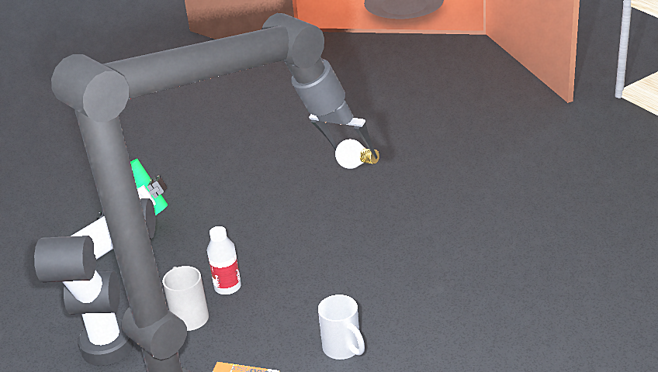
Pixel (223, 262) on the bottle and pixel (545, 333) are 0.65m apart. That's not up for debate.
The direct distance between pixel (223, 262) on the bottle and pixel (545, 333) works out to 0.65m.
